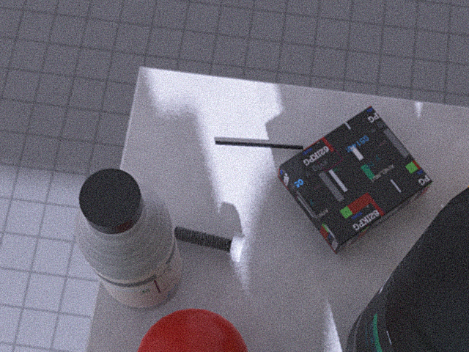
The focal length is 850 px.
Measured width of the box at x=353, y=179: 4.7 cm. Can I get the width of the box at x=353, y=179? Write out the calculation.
Actual size = 4.7 cm, as given
Answer: 4.7 cm
